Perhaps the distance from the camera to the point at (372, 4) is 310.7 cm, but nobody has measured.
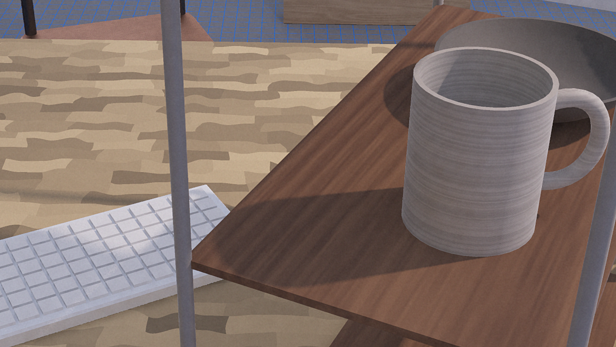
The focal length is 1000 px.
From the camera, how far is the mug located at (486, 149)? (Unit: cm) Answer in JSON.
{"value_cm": 48.8}
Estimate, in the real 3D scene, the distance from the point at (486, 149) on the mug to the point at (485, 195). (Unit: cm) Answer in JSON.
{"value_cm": 2.6}
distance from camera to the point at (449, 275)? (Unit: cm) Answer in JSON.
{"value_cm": 50.7}
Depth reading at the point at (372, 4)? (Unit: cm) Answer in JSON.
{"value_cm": 366.7}
